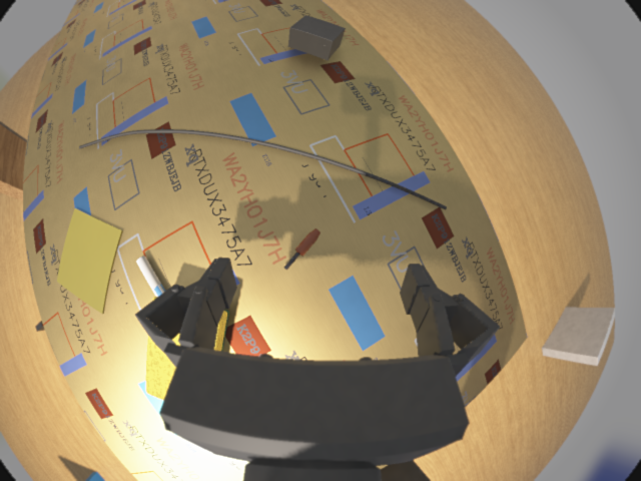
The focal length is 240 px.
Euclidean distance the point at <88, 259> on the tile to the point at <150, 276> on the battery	93 millimetres.
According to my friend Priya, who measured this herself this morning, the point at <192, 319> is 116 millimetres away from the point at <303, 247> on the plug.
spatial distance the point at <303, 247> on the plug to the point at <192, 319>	116 millimetres.
